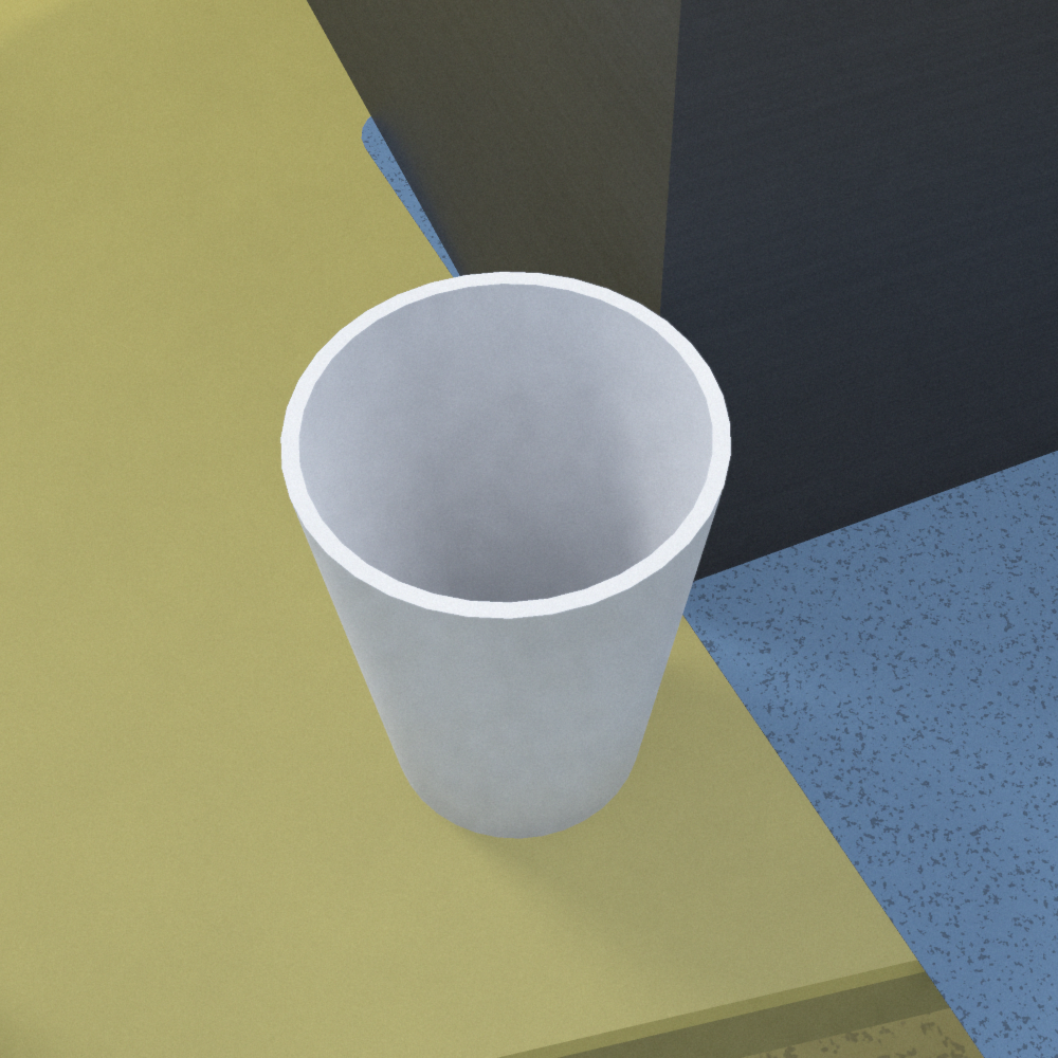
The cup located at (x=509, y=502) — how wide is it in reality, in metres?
0.072
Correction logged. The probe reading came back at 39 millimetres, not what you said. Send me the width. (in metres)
0.039
